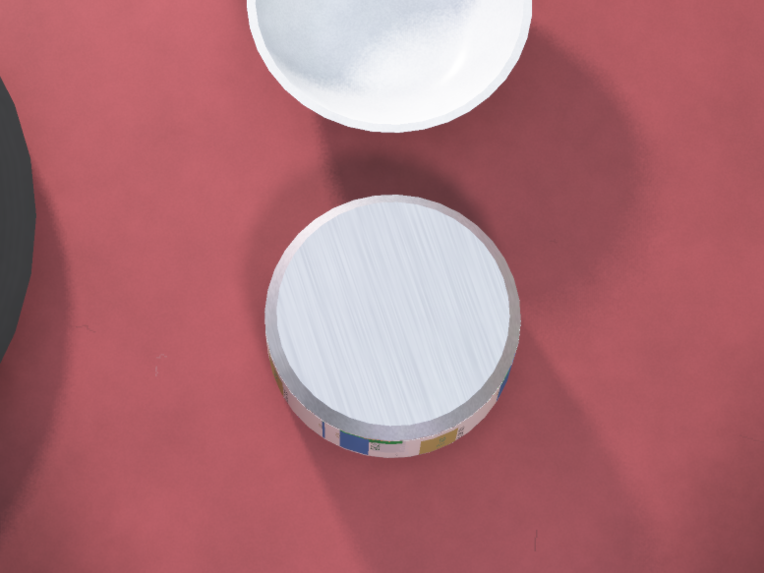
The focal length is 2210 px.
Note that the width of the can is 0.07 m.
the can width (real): 0.07 m.
